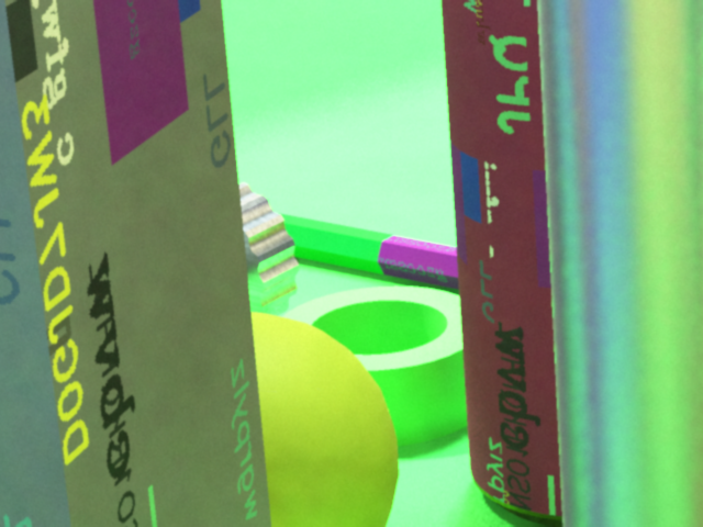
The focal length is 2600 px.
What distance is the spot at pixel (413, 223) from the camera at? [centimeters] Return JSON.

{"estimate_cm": 71.4}

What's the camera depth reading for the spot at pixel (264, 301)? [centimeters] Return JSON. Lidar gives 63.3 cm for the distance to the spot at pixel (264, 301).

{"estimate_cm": 63.3}

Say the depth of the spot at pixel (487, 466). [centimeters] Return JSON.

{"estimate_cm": 54.4}

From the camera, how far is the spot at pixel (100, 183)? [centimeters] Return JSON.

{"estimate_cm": 39.6}

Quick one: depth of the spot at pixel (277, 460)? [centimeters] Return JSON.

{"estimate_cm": 48.4}

